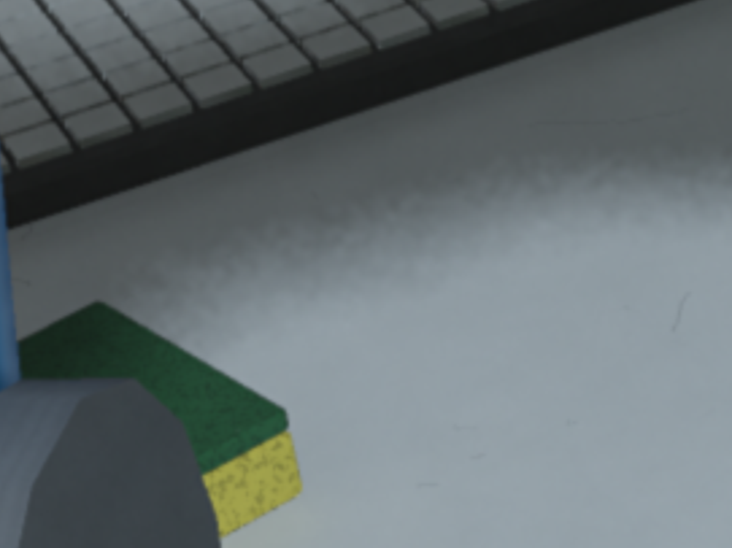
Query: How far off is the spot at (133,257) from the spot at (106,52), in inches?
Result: 4 inches
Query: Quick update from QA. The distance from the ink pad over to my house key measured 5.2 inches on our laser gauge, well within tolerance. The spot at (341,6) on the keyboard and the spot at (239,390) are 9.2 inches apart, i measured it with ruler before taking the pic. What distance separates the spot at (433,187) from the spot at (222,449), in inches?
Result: 6.8 inches
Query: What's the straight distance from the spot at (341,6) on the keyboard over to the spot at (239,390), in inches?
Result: 9.2 inches
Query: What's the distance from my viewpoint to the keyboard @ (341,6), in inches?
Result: 45.5 inches
